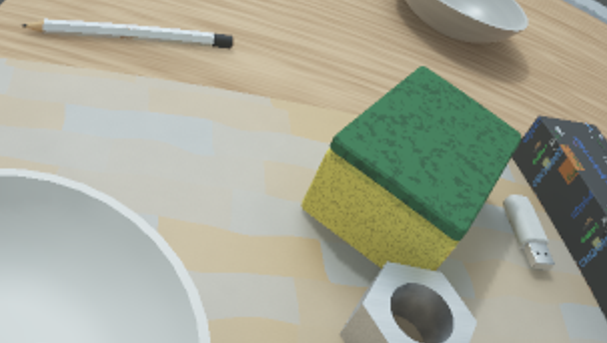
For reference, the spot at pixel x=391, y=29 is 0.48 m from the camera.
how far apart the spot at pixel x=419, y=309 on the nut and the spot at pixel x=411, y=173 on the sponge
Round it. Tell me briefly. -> Straight line: 0.06 m.
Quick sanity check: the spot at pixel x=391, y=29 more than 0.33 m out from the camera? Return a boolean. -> true
